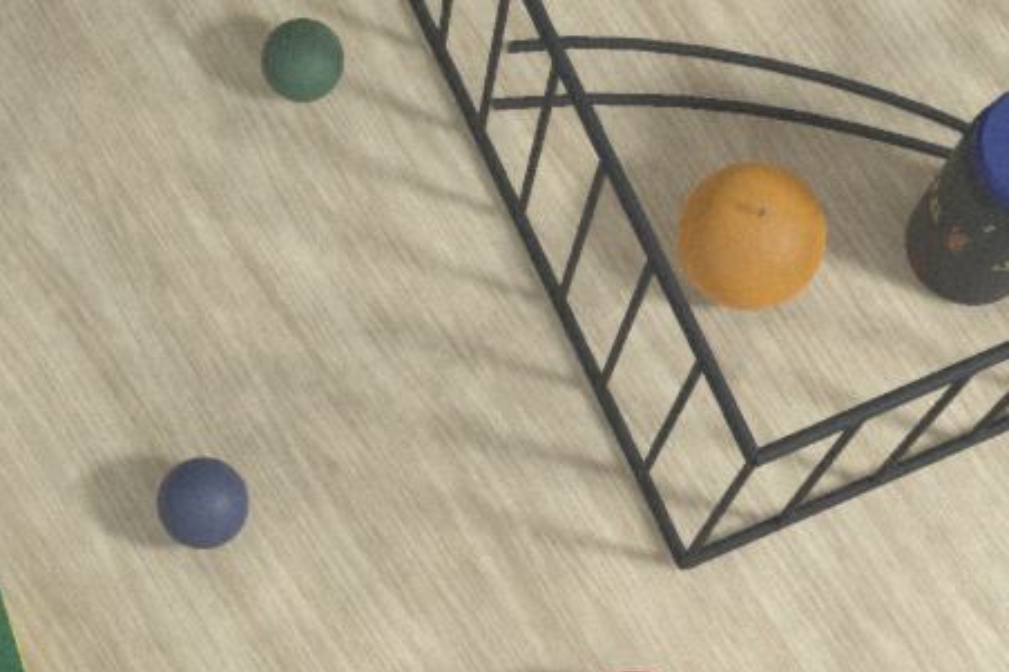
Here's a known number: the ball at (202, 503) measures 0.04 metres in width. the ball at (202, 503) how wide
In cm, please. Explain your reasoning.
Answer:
Real size ≈ 4.0 cm (your figure)
No estimate is needed, so the answer is 4.0 cm.
